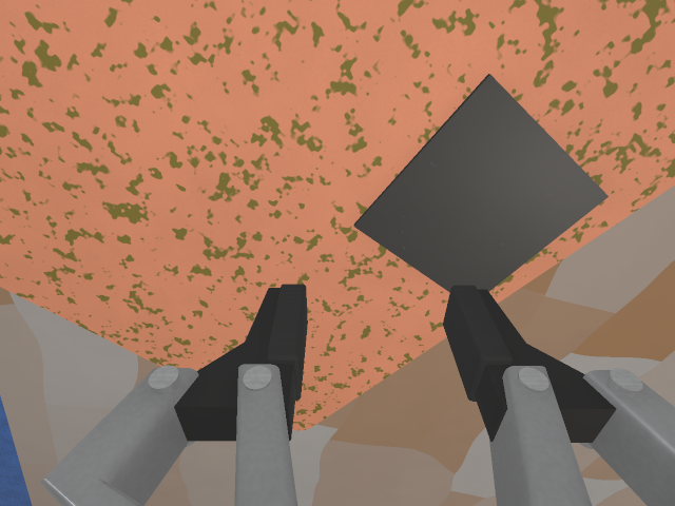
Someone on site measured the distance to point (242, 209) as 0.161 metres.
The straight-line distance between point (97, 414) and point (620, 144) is 0.326 metres.
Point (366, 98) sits 0.137 metres from the camera.
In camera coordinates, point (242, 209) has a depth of 0.161 metres.
